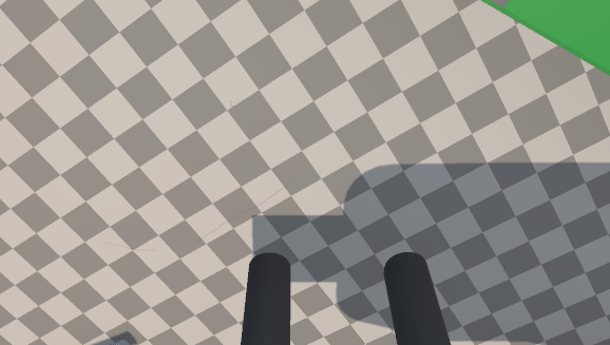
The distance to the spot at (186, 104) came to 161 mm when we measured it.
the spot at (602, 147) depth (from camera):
169 mm
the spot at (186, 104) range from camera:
161 mm
